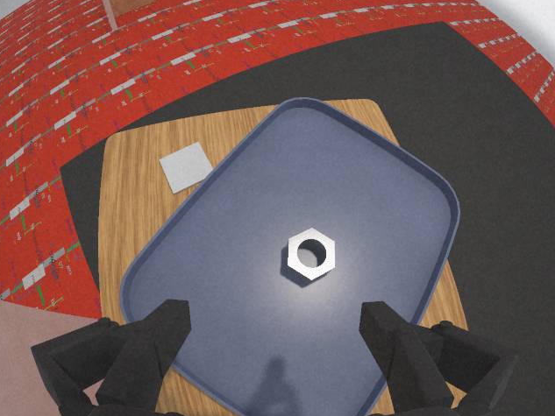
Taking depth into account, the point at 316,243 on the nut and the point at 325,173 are 8 centimetres apart.
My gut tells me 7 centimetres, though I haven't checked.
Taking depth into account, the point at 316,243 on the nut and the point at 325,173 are 8 centimetres apart.
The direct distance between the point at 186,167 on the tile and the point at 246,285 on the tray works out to 13 centimetres.
